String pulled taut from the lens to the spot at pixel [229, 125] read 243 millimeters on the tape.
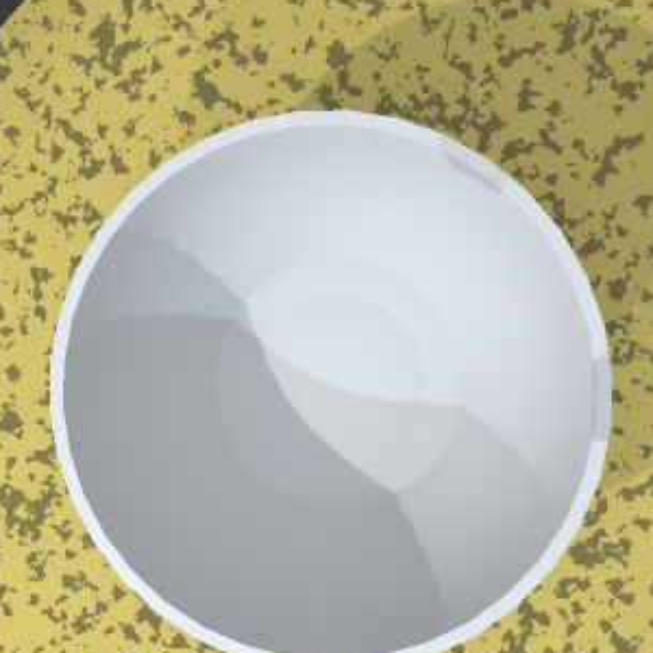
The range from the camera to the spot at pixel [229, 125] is 243 millimeters.
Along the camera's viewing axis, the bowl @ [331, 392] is 236 millimeters out.
